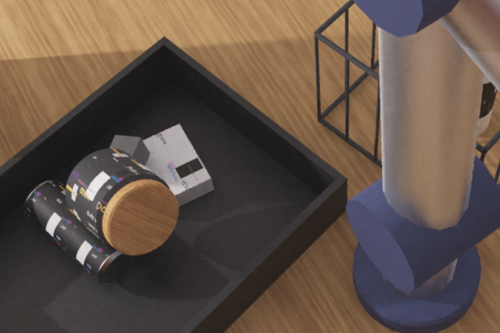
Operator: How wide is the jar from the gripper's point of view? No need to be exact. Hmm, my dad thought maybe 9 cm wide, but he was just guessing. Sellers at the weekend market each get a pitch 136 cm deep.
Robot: 8 cm
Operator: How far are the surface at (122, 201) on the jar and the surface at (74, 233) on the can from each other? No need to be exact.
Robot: 12 cm
